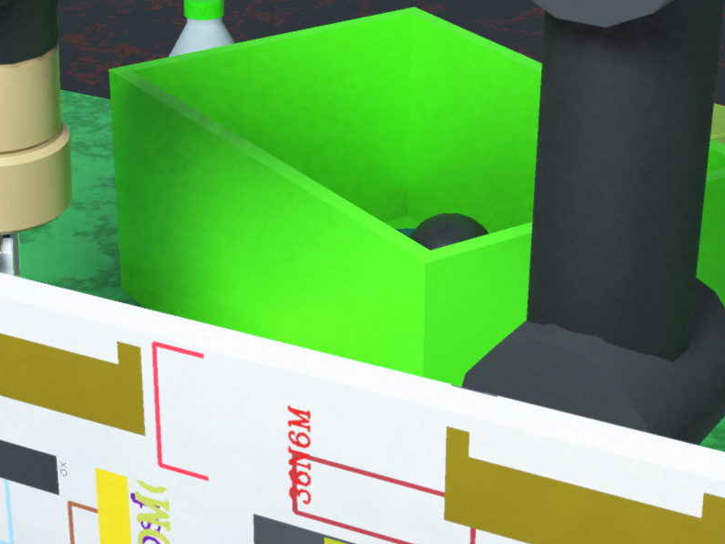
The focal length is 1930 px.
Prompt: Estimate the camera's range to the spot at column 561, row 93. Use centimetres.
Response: 81.5 centimeters

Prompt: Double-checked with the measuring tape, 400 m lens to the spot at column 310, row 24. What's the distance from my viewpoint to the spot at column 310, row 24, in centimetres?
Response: About 397 centimeters, going by the photo. Is 400 m a typo?

